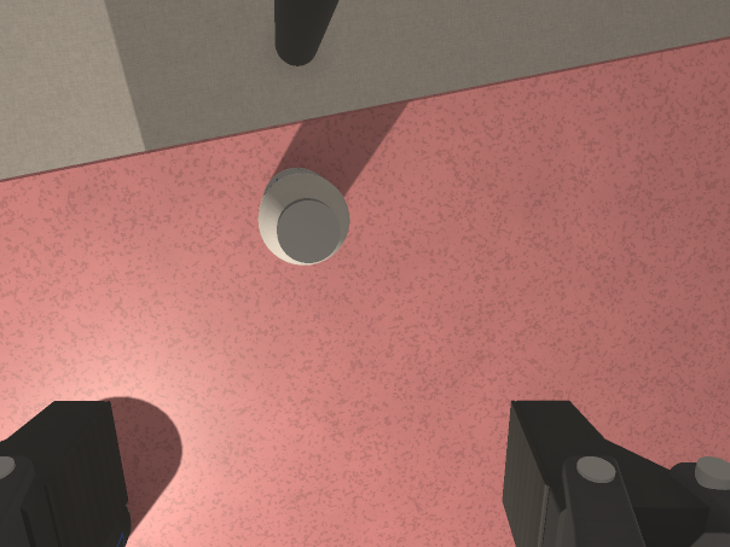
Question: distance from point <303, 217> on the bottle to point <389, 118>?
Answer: About 0.172 metres

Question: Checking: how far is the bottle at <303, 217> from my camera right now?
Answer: About 0.279 metres

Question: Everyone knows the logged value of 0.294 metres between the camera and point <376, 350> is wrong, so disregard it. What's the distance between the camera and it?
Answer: About 0.457 metres

